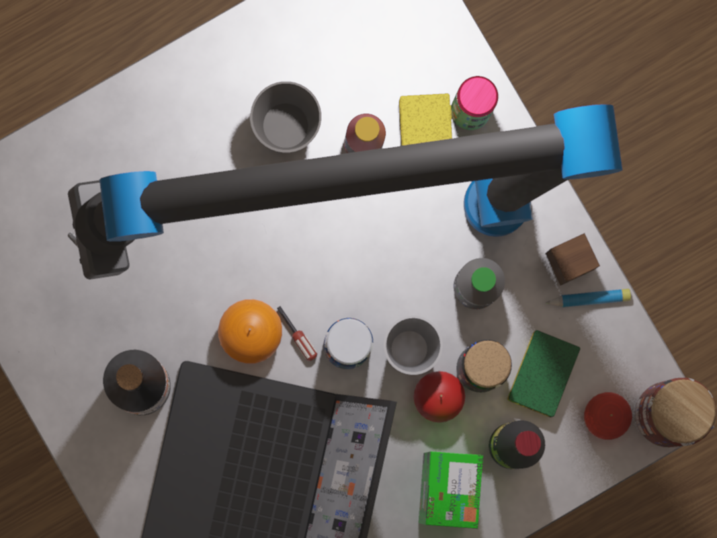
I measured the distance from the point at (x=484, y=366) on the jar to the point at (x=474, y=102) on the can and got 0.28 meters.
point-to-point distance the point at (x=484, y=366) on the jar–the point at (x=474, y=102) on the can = 0.28 meters.
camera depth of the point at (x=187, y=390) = 2.97 meters.
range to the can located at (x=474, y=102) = 2.9 meters.
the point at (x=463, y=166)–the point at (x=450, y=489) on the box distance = 0.45 meters.
